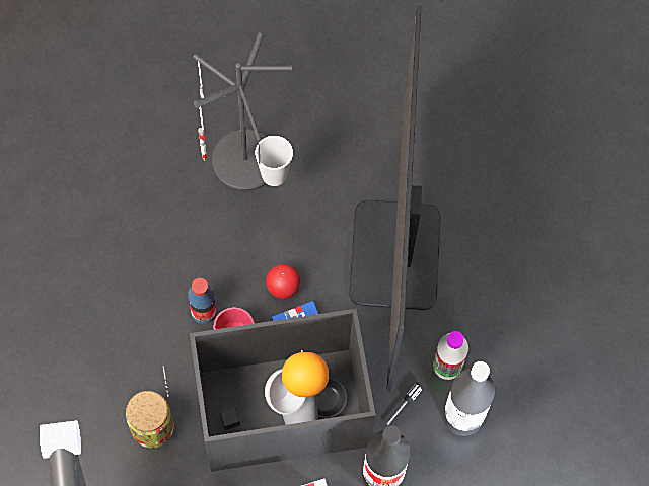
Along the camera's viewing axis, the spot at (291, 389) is 278 cm out.
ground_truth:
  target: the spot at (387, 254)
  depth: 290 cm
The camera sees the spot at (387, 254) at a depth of 290 cm.
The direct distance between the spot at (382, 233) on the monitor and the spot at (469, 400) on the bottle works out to 44 cm.
